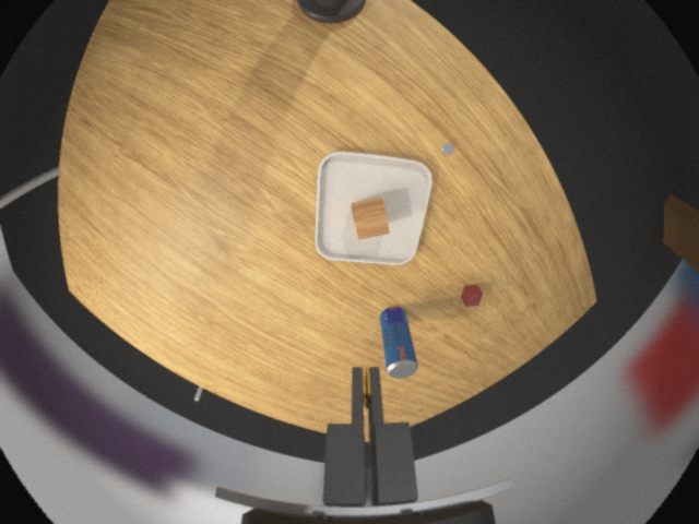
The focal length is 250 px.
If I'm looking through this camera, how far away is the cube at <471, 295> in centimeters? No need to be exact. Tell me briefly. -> The scene depth at the cube at <471, 295> is 41cm.
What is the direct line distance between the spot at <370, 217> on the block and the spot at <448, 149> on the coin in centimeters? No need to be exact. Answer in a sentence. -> As the crow flies, the spot at <370, 217> on the block to the spot at <448, 149> on the coin is 15cm.
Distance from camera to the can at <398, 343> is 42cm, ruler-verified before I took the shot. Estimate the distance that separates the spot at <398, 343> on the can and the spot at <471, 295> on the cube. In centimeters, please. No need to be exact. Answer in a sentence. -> From the spot at <398, 343> on the can to the spot at <471, 295> on the cube it is 18cm.
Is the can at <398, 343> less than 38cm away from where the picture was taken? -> No.
